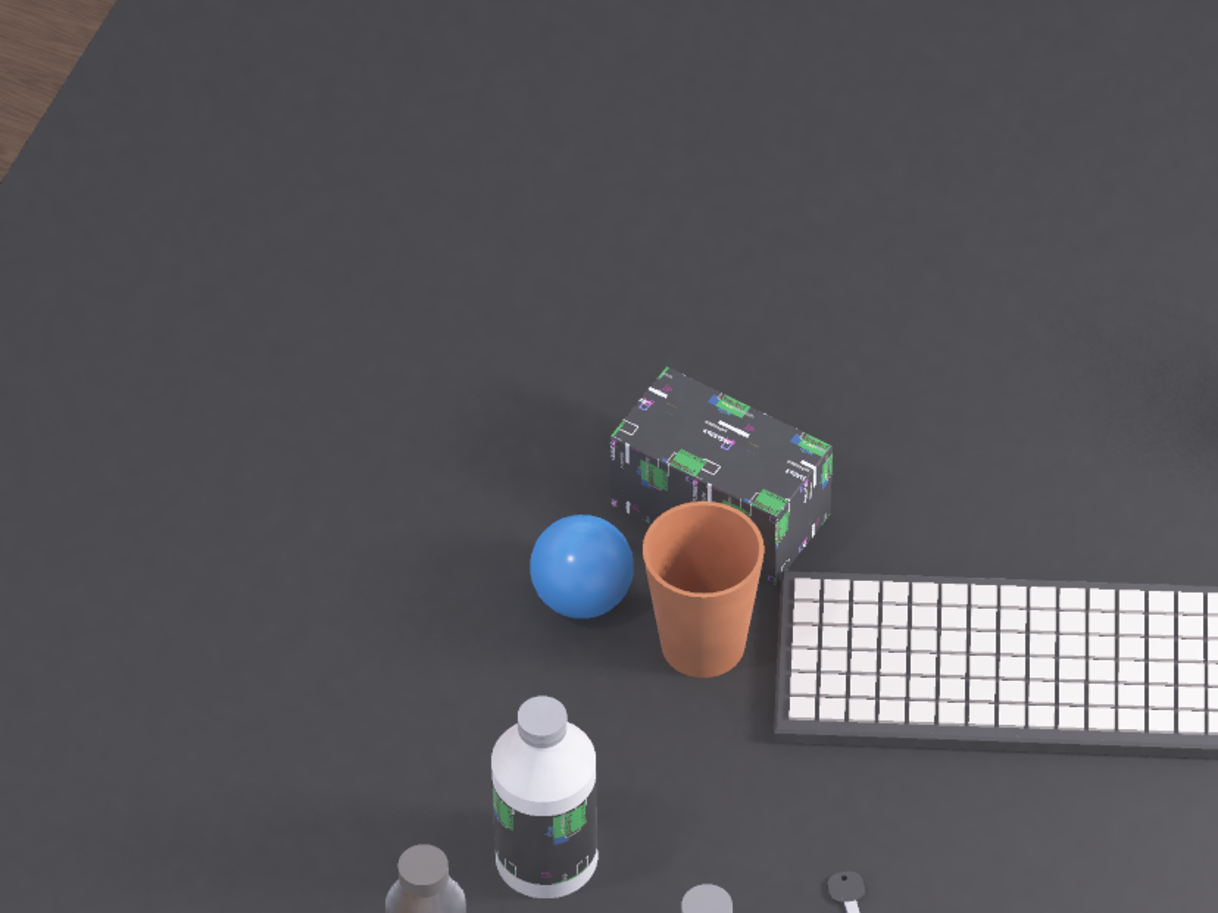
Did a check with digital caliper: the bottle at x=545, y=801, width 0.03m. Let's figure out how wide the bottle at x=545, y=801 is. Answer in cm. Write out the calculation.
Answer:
Real size ≈ 3.0 cm (your figure)
There's nothing to calculate: the width is 3.0 cm.
